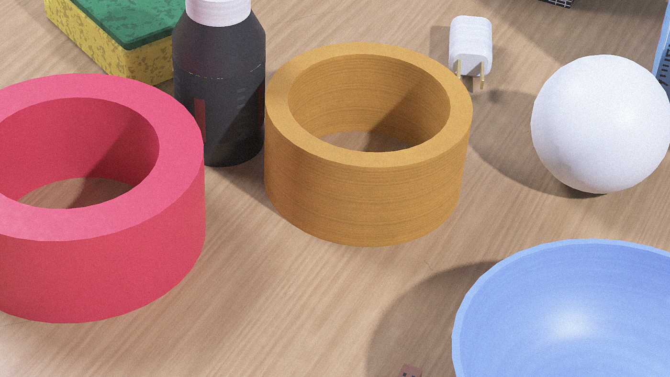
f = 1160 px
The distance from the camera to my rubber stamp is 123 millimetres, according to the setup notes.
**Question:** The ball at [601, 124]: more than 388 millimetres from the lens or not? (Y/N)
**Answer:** Y.

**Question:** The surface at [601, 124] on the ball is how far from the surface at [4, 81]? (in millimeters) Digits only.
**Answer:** 311

